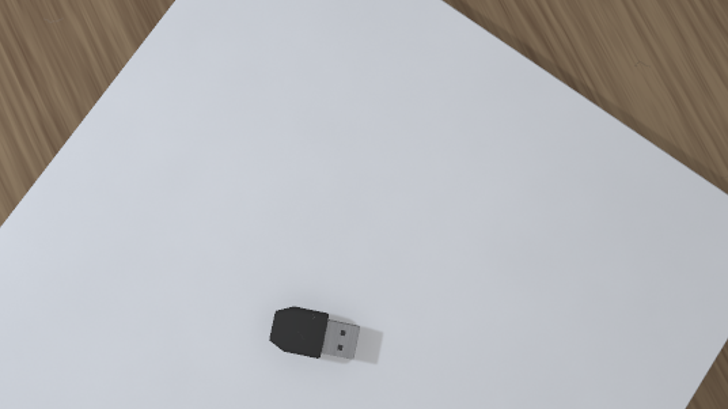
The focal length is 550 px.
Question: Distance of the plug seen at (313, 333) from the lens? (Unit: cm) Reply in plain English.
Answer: Looks like 19.8 centimeters.

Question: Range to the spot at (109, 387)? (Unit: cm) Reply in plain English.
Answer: Around 20 centimeters.

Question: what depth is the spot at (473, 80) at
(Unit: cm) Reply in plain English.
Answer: 22 centimeters from the camera.

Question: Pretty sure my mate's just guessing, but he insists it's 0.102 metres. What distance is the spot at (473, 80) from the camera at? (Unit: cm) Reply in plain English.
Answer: The camera is 22 centimeters from the spot at (473, 80).

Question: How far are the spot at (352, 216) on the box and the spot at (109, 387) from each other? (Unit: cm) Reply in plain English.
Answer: That's roughly 10.9 centimeters.

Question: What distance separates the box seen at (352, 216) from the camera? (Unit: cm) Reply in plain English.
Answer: Depth: 21.2 centimeters.

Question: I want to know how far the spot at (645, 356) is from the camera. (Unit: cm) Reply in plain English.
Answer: Looks like 21.1 centimeters.

